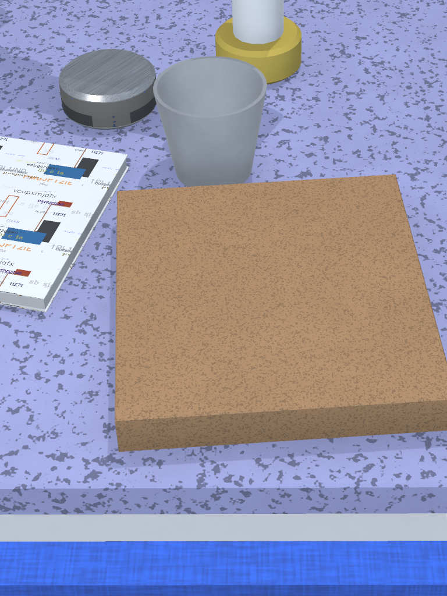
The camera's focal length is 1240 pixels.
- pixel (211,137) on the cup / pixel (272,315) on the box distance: 18.1 cm
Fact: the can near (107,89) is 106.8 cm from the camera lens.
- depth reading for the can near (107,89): 106.8 cm
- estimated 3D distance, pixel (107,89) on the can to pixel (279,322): 32.4 cm
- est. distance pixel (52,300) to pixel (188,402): 17.3 cm
